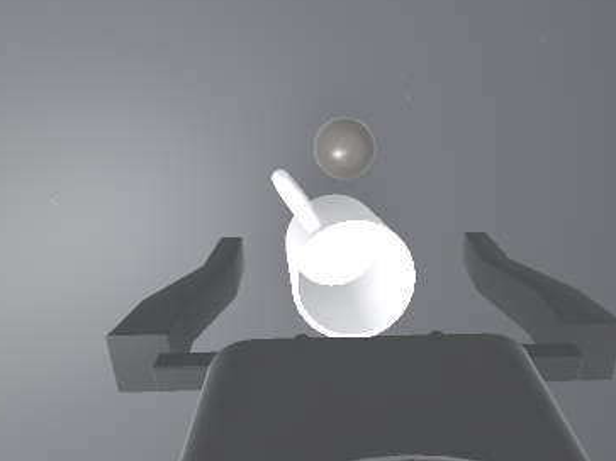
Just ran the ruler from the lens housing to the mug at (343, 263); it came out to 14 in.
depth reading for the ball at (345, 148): 12 in
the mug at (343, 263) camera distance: 14 in
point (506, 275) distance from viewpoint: 6 in
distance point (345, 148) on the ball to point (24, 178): 9 in
